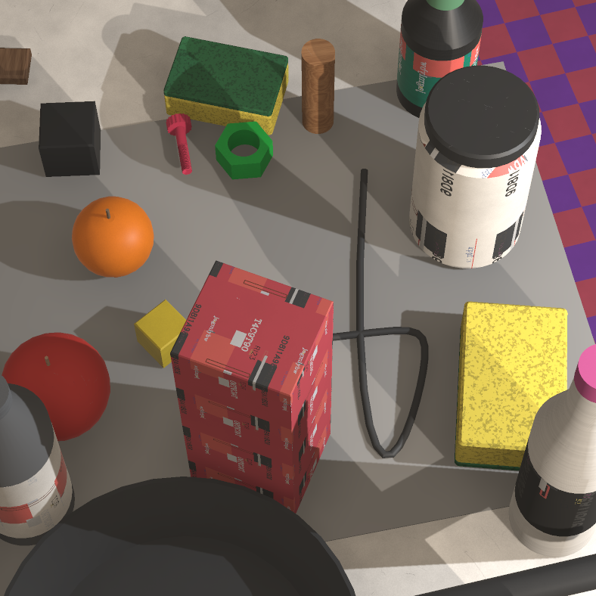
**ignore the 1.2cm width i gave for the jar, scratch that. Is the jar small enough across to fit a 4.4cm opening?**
nope

